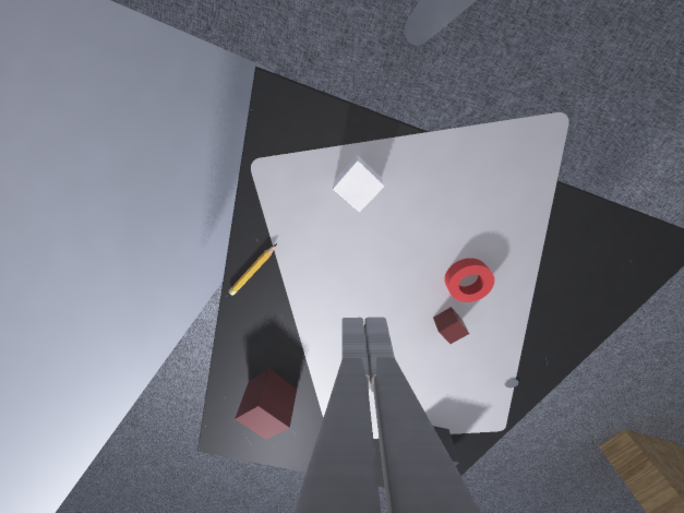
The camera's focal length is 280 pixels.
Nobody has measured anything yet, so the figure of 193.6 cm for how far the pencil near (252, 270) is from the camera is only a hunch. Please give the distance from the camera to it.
Around 38 cm.
